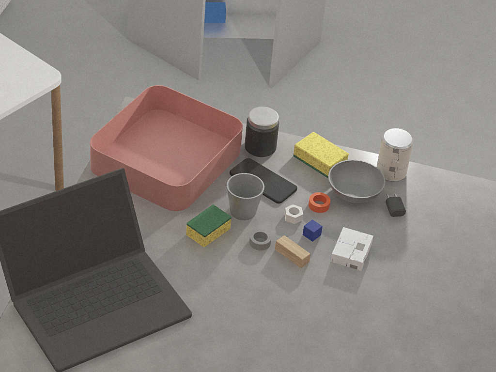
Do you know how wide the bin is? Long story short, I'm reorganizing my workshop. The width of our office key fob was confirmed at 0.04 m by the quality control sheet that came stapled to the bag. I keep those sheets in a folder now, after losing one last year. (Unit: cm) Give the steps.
Distance ~ 298.8 cm
Opposite edges: (111, 119), (221, 173)
Size in pixels = sqrt((221 - 111)**2 + (173 - 119)**2) = 123 px
Focal length ~ 1270 px
Physical size = distance * size in pixels / focal length = 298.8 * 123 / 1270 = 28.9 cm
